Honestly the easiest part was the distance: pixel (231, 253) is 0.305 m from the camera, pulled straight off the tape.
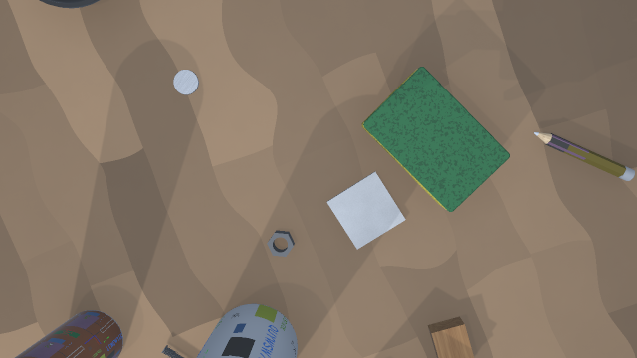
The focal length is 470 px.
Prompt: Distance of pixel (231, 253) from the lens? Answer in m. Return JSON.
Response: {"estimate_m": 0.305}

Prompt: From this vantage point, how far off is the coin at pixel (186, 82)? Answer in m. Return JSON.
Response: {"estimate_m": 0.293}

